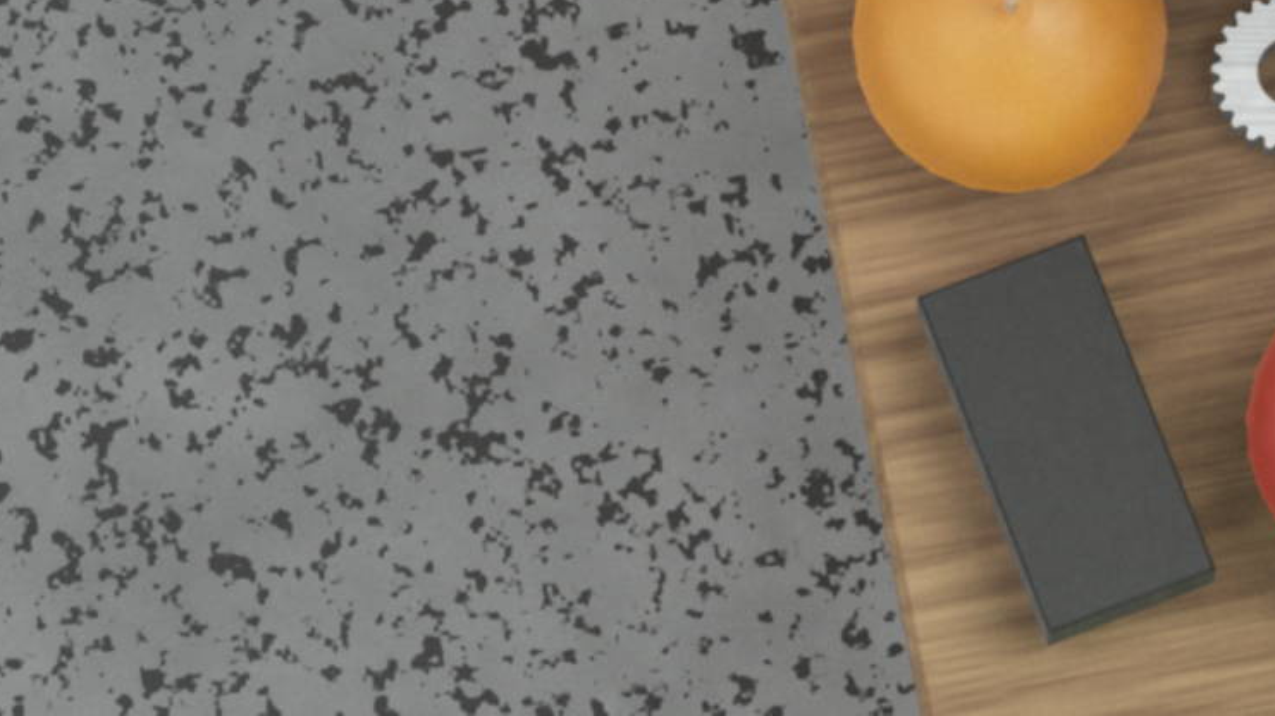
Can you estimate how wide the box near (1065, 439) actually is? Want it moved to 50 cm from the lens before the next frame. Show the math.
Distance ~ 199.2 cm
Opposite edges: (980, 473), (1151, 406)
Apparent size = sqrt((1151 - 980)**2 + (473 - 406)**2) = 184 px
Focal length ~ 9820 px
Actual size = distance * apparent size / focal length = 199.2 * 184 / 9820 = 3.7 cm
